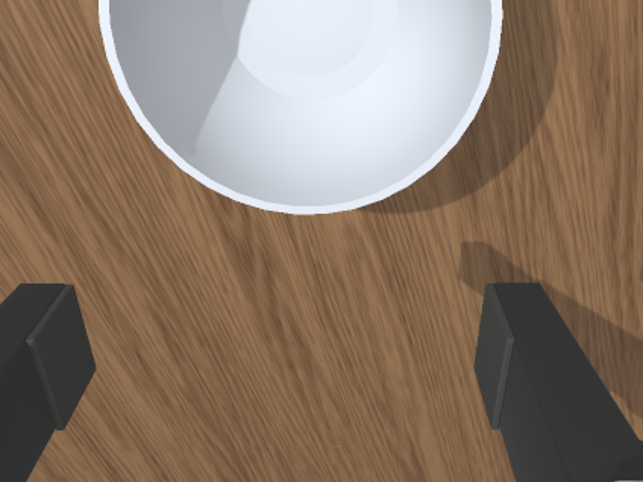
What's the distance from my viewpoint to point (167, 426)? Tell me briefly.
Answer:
Approximately 318 millimeters.
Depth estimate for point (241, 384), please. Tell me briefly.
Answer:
The depth is 300 millimeters.
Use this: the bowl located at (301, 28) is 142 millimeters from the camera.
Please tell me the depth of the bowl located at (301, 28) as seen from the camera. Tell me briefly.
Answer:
142 millimeters, going by the figure you gave.
